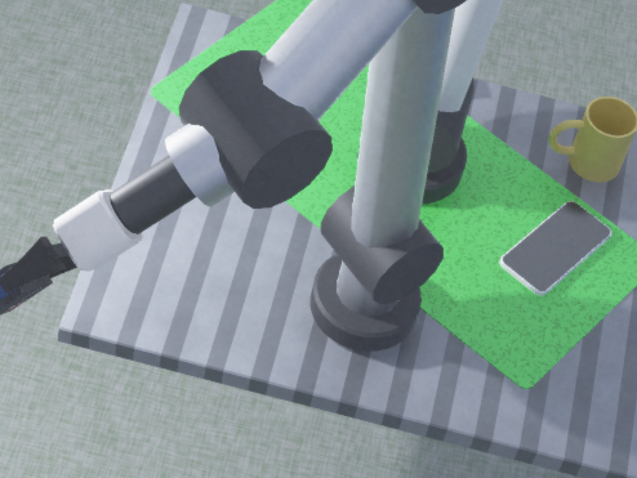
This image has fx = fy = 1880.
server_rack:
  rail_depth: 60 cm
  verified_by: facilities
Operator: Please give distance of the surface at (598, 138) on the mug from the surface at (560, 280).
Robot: Approx. 19 cm.
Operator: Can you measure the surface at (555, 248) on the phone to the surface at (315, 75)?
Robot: Approx. 70 cm.
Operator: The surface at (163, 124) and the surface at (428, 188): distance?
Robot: Approx. 33 cm.
